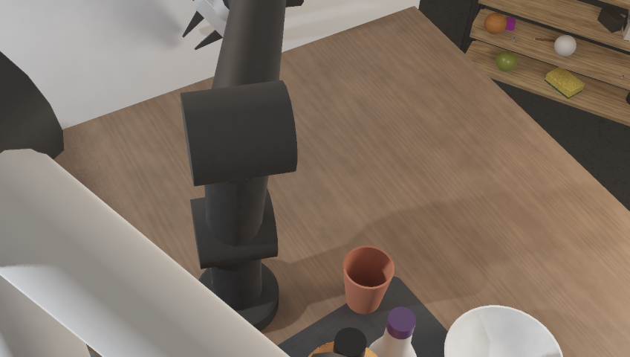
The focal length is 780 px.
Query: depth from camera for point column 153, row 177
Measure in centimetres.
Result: 124.2
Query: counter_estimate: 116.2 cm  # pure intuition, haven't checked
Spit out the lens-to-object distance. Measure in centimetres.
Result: 124.2
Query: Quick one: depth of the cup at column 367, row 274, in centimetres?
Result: 110.8
